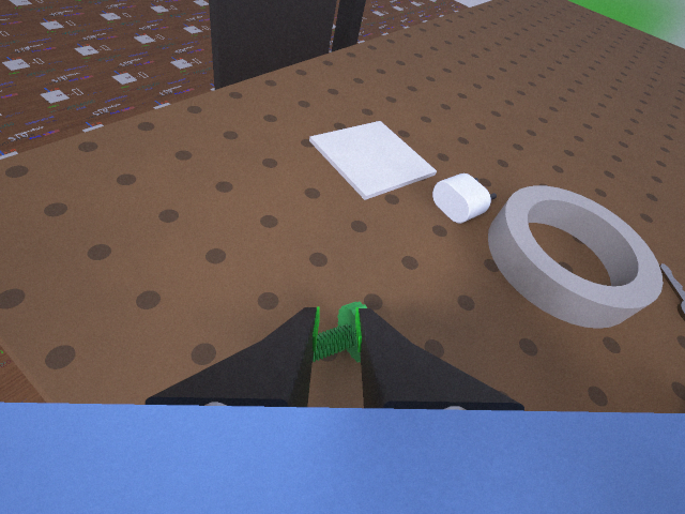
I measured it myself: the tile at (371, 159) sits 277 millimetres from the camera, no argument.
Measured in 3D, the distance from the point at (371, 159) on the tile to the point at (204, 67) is 2128 millimetres.
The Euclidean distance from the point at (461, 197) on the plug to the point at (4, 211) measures 256 millimetres.
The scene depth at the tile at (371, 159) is 277 millimetres.
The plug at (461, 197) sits 242 millimetres from the camera.
